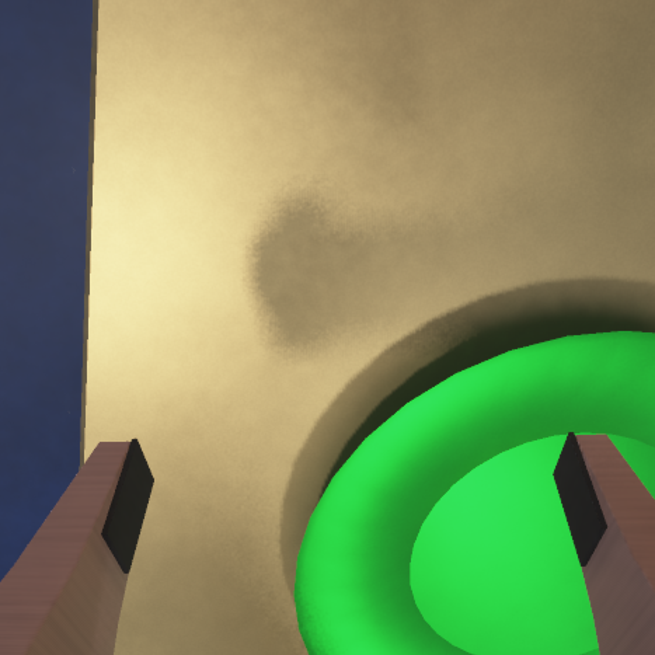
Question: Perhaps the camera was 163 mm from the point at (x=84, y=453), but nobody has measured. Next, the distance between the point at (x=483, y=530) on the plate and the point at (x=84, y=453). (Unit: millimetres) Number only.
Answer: 138

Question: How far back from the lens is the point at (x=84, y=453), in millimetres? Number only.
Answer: 194

